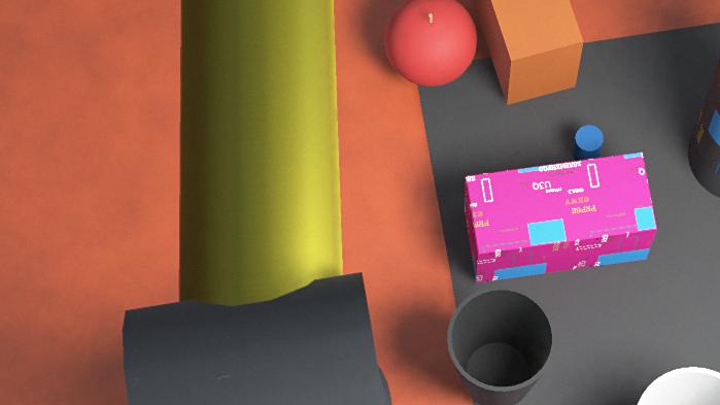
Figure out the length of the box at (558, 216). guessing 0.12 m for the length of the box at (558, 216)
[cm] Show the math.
Distance ≈ 125.7 cm
Opposite edges: (468, 229), (651, 204)
Apparent size = √((651 − 468)² + (229 − 204)²) = 185 px
Focal length ≈ 1750 px
Actual size = distance × apparent size / focal length = 125.7 × 185 / 1750 = 13.3 cm
